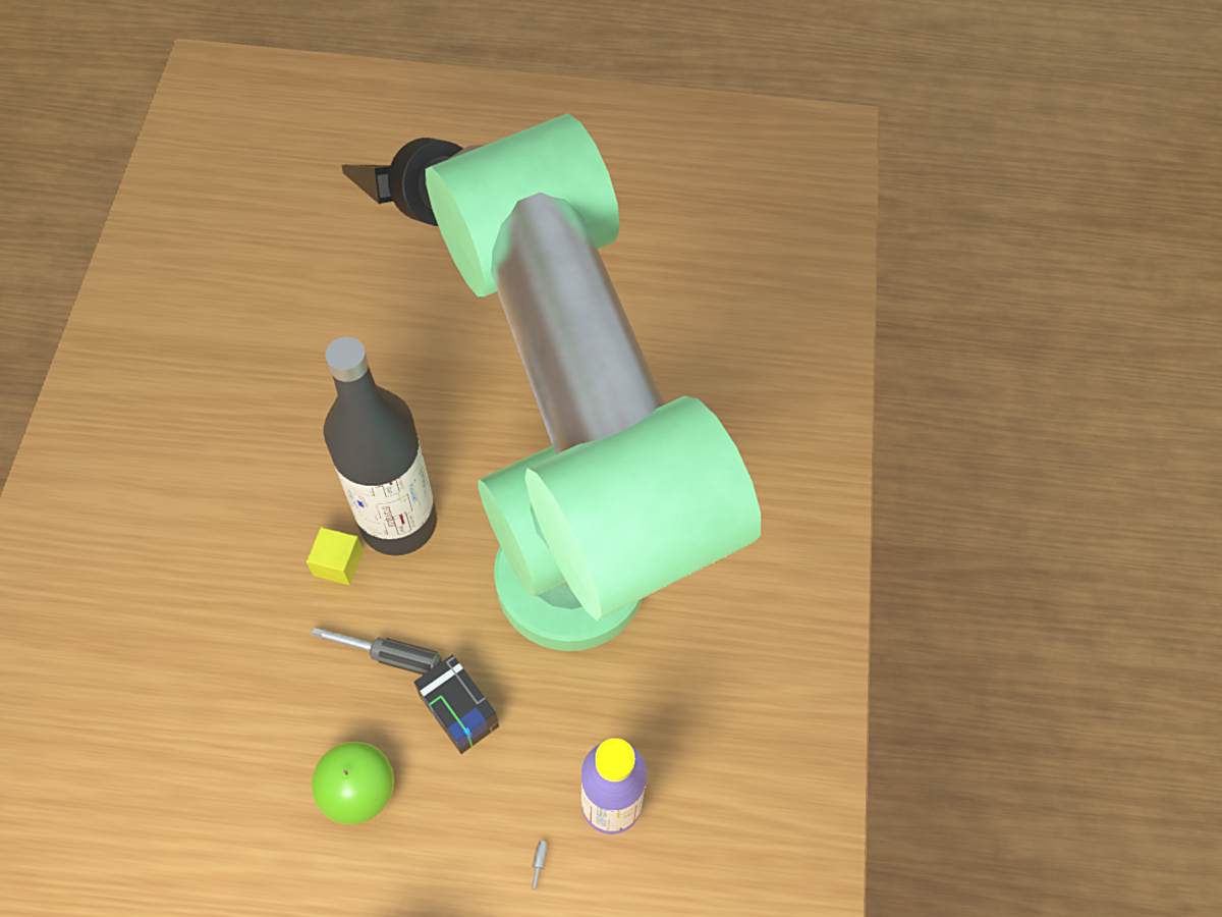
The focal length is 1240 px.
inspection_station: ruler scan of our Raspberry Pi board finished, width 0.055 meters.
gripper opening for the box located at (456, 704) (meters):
0.044
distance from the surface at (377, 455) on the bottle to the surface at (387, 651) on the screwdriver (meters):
0.205
